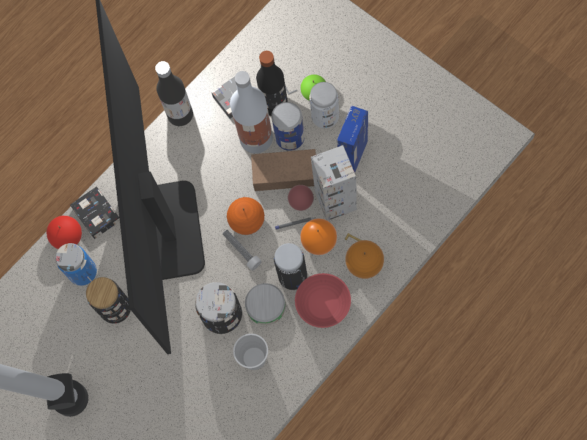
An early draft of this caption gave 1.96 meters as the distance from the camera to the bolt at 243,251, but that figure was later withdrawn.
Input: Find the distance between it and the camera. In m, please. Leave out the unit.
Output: 2.3
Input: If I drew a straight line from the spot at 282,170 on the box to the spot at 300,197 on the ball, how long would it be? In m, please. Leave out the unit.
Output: 0.08
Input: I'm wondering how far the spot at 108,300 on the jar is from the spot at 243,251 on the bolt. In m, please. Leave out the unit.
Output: 0.31
